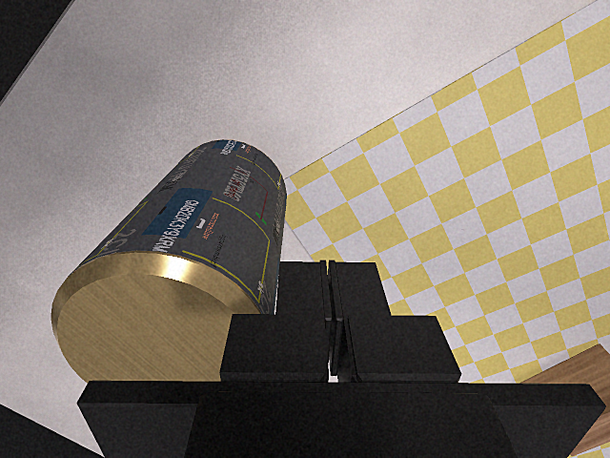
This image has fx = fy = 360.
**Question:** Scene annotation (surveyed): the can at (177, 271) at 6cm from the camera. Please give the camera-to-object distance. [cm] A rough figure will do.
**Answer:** 6cm

